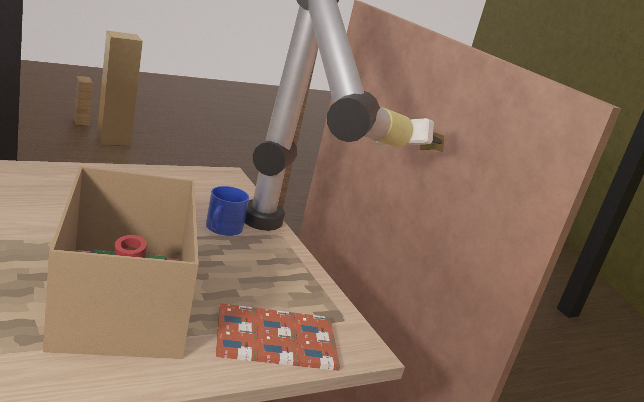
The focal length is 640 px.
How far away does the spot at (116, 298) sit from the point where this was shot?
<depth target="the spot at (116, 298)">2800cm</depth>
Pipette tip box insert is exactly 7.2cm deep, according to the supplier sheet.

I think there's been a mix-up: it looks like 90.9cm, not 2800cm.

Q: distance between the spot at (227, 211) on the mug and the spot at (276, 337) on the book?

~37.1cm.

